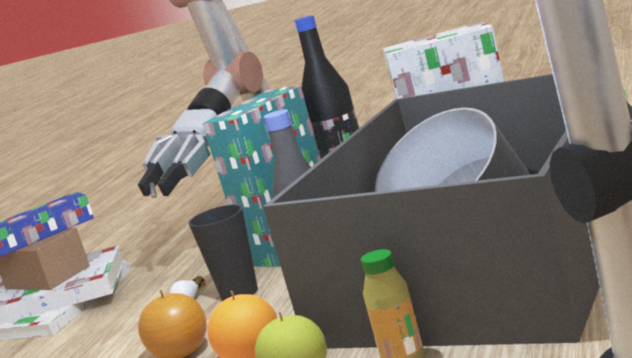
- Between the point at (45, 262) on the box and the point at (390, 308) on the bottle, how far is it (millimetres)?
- 613 millimetres.
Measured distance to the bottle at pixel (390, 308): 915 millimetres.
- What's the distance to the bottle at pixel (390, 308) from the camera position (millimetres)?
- 915 millimetres.
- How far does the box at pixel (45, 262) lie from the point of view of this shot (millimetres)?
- 1329 millimetres.
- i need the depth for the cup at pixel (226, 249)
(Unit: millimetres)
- 1203 millimetres.
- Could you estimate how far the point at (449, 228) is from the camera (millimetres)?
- 913 millimetres.
